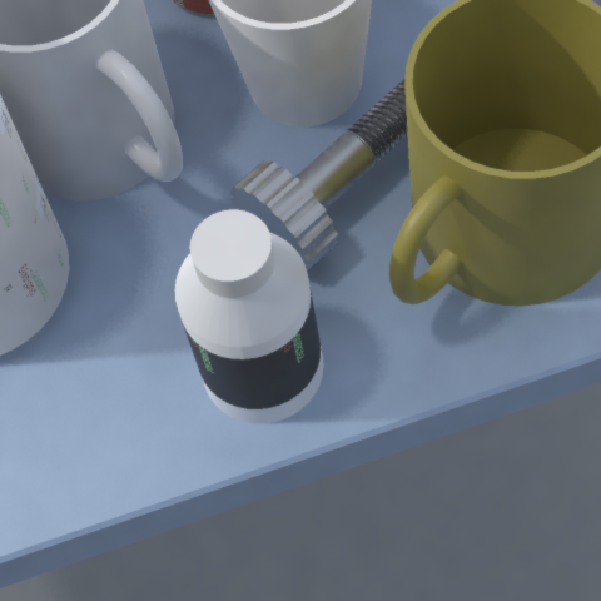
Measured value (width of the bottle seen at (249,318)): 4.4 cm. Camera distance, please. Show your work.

Actual size = 4.4 cm (given)
Edge pixels: (188, 336), (310, 295)
Size in pixels = sqrt((310 - 188)^2 + (336 - 295)^2) = 129 px
Focal length ≈ 1620 px
Depth = focal length * actual size / size in pixels = 1620 * 4.4 / 129 = 55.3 cm
